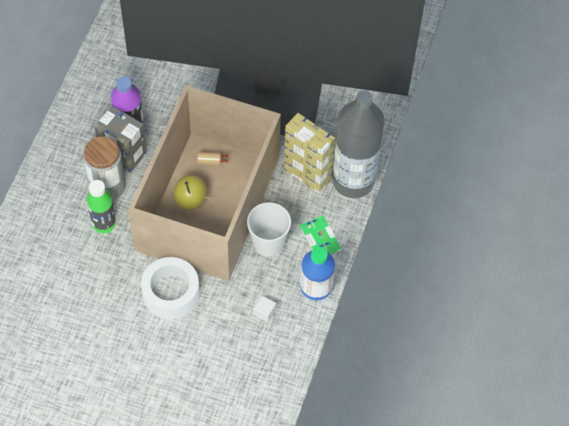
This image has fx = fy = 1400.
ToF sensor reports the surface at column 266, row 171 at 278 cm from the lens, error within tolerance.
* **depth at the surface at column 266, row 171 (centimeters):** 278
